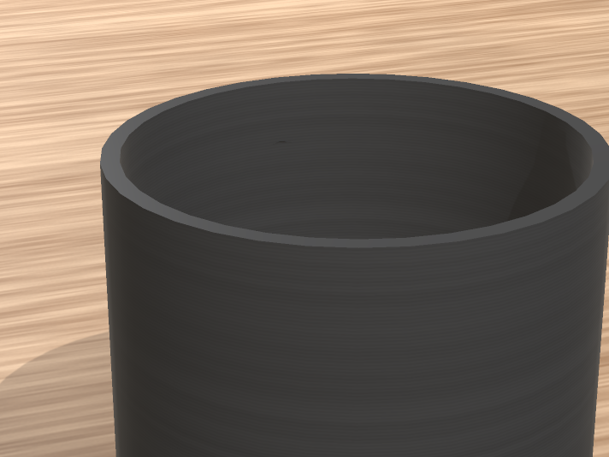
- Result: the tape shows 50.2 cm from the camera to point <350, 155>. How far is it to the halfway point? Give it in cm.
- 25.1 cm
